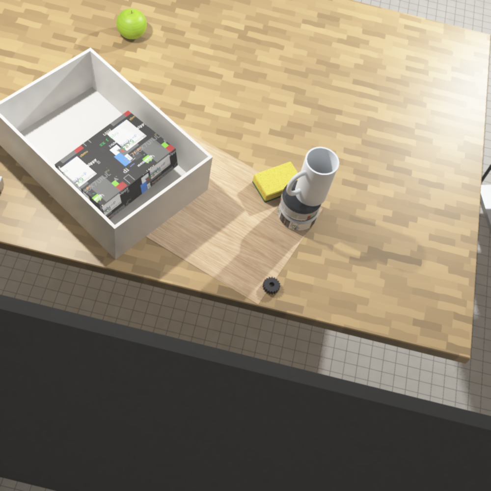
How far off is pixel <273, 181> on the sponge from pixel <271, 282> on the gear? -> roughly 0.24 m
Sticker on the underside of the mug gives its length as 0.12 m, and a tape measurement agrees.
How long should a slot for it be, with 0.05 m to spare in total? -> That comes to 0.17 m.
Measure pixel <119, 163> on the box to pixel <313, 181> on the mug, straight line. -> It comes to 0.38 m.
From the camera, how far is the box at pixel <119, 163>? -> 1.53 m from the camera.
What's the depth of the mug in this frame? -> The depth is 1.49 m.
